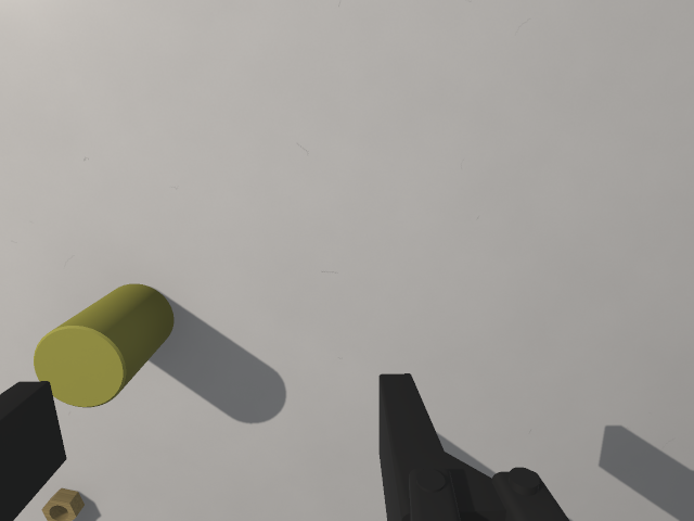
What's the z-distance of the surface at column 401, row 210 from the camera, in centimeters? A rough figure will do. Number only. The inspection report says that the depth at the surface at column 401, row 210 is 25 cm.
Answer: 25
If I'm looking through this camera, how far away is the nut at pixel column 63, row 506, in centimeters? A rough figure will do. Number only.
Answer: 29
